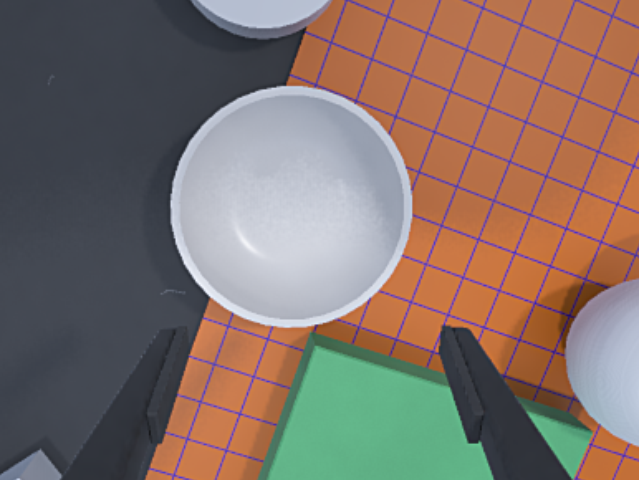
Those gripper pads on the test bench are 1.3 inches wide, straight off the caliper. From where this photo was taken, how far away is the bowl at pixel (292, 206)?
9.2 inches.

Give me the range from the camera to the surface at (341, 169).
9.1 inches.

